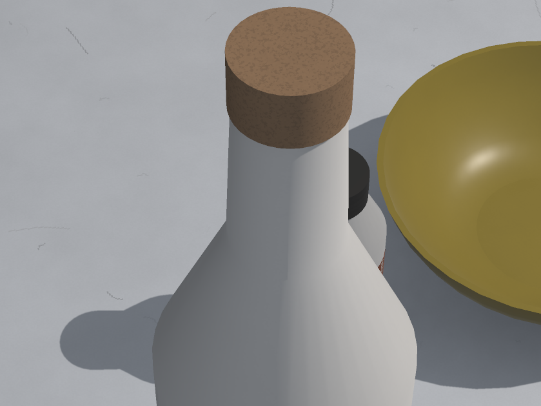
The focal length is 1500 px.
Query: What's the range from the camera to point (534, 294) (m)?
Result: Roughly 0.674 m
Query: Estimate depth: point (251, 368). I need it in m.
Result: Roughly 0.395 m
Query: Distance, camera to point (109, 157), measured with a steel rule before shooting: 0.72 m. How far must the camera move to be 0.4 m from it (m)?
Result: 0.32 m
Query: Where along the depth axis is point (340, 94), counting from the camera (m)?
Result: Roughly 0.335 m
